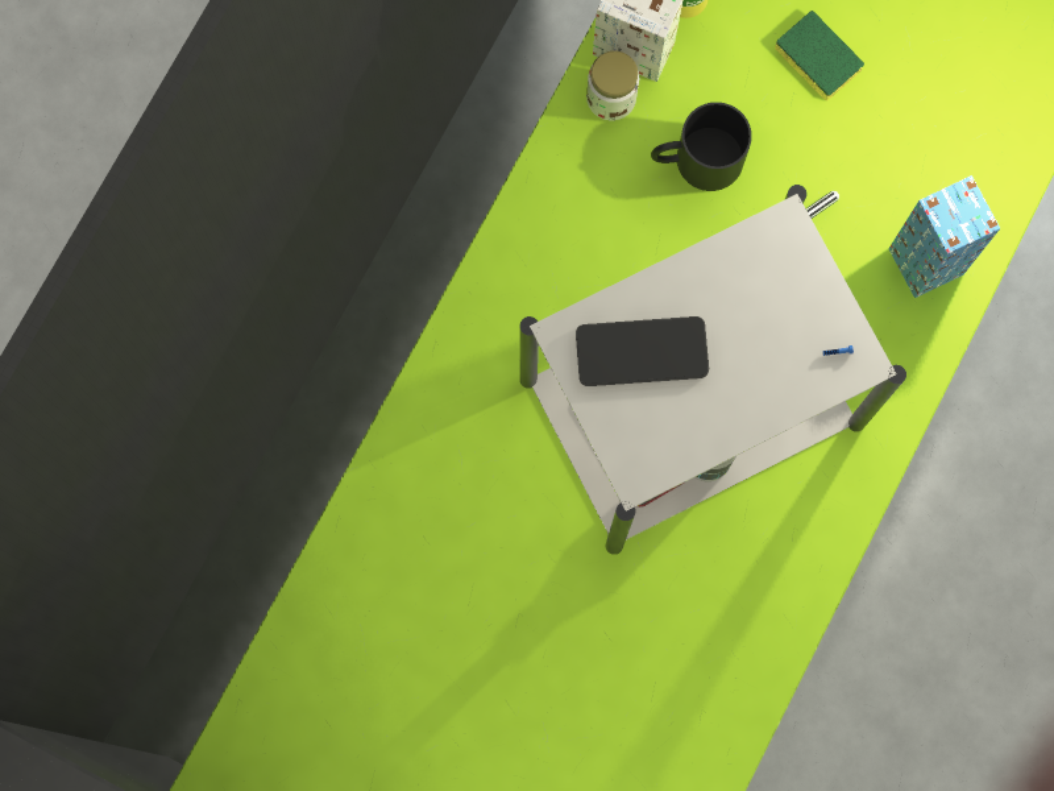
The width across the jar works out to 0.06 m.
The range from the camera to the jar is 2.72 m.
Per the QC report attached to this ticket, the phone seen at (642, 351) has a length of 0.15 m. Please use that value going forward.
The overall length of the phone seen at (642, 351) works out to 0.15 m.
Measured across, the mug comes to 0.11 m.
